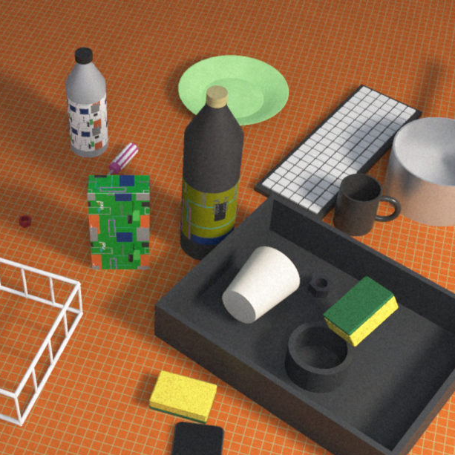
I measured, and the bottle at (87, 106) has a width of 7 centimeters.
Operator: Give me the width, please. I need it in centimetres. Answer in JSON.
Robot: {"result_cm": 7}
